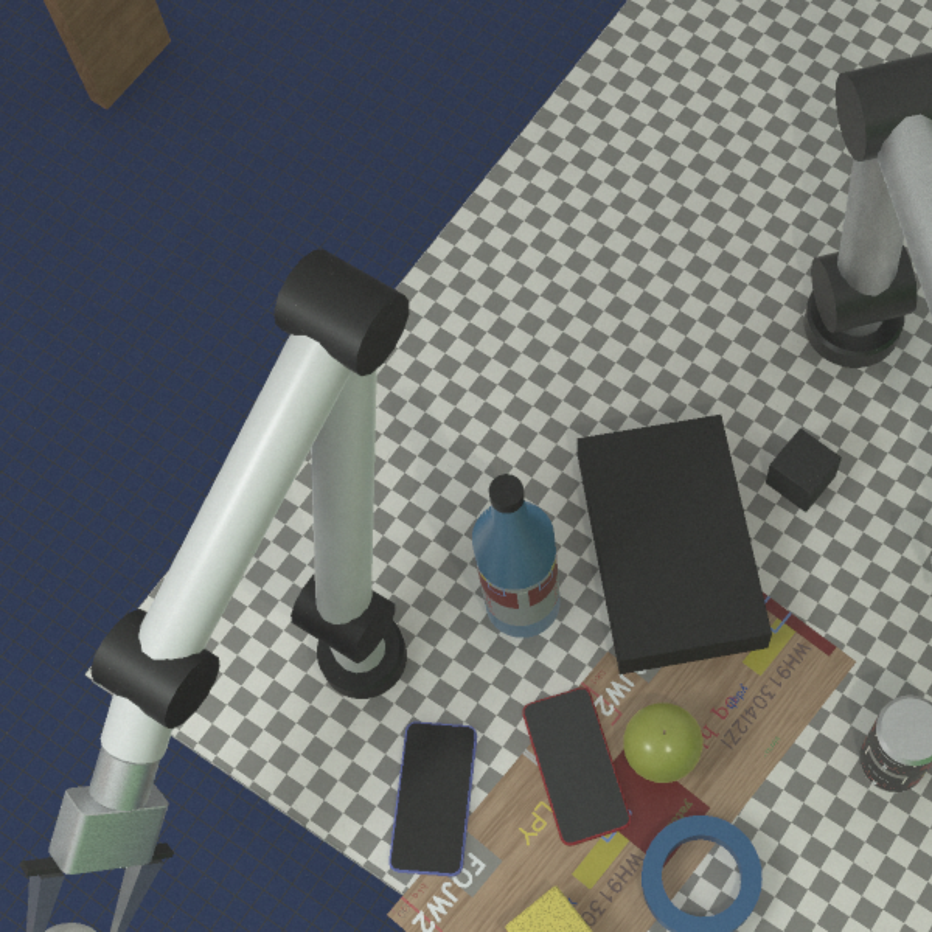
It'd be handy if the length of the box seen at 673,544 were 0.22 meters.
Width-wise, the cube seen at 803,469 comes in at 0.06 meters.
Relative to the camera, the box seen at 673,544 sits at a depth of 1.69 meters.
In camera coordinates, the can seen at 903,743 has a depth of 1.54 meters.
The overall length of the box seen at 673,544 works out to 0.25 meters.
